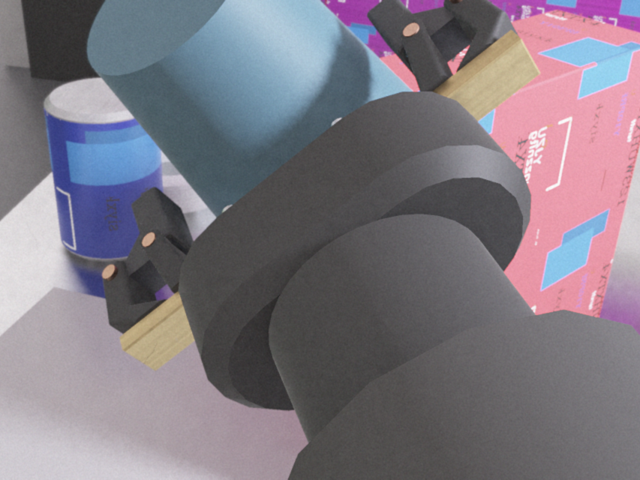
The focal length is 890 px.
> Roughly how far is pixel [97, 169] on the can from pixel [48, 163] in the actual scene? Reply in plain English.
Around 233.1 centimetres, point to point.
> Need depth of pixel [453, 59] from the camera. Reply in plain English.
The depth is 36.8 centimetres.
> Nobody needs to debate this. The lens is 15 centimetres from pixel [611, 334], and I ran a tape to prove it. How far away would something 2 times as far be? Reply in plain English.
It works out to 30 centimetres.
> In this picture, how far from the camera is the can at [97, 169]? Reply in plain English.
58.3 centimetres from the camera.
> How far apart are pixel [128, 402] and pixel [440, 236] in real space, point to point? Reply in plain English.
I get 35.1 centimetres.
